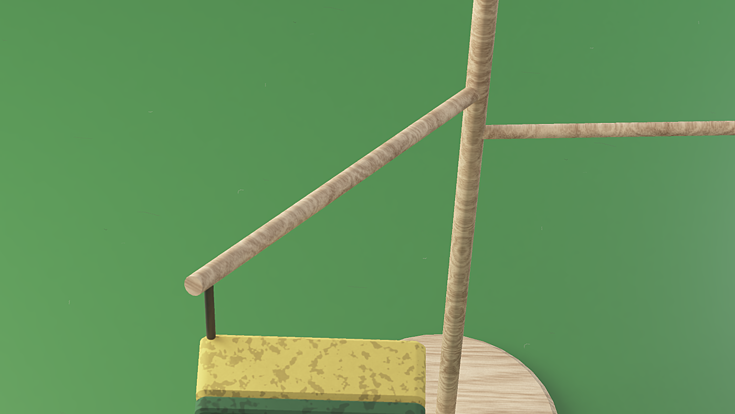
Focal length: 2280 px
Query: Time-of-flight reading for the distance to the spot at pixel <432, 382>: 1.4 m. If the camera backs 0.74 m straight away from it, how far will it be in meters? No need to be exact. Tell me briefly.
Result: That comes to 2.14 m.
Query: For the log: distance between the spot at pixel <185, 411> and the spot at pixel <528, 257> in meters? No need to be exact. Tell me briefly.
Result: Straight line: 0.25 m.
